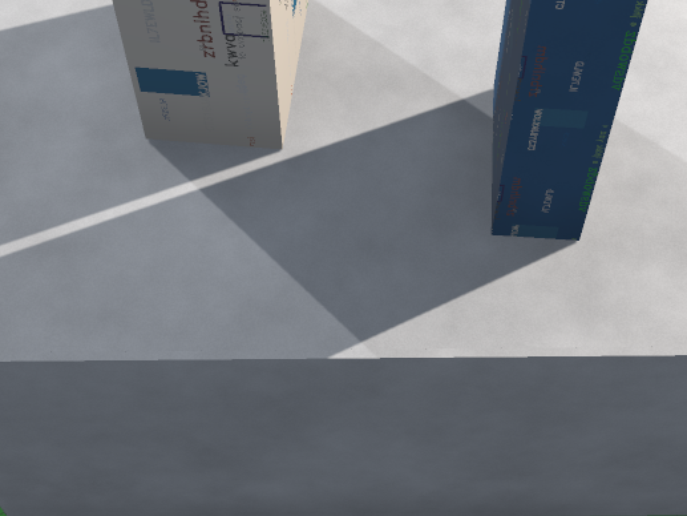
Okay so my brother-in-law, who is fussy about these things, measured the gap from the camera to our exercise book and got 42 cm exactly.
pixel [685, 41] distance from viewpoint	54.5 cm.
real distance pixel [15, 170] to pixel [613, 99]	26.1 cm.
